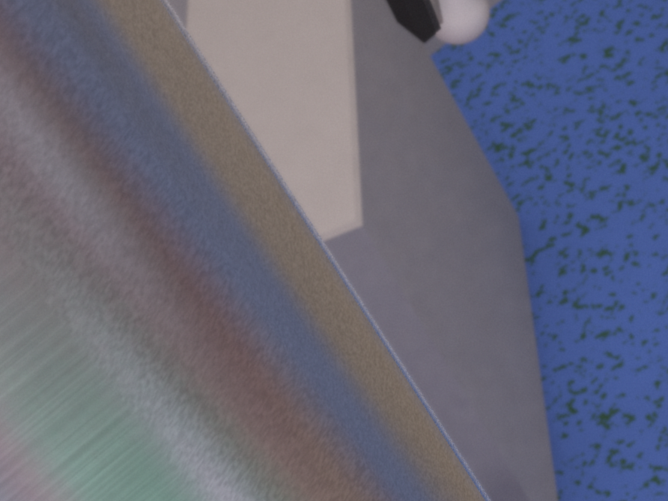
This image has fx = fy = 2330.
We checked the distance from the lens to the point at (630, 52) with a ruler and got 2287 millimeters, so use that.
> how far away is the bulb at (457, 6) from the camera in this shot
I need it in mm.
about 684 mm
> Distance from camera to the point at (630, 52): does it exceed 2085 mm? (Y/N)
Y
